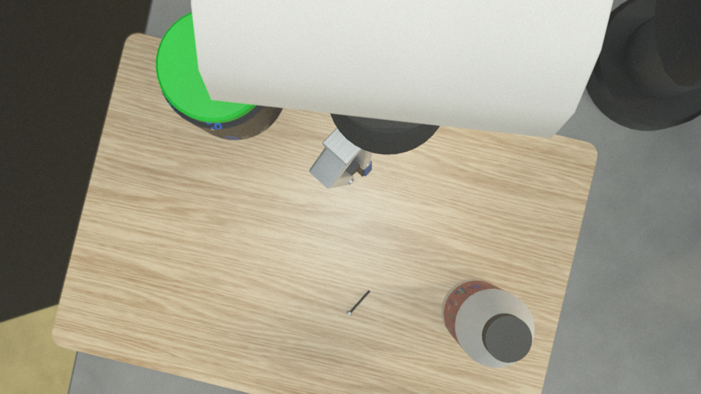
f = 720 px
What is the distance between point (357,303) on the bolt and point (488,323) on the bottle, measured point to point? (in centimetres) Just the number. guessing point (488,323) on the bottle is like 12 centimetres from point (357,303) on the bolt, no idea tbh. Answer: 15
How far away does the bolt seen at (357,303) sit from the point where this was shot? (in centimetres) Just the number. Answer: 59
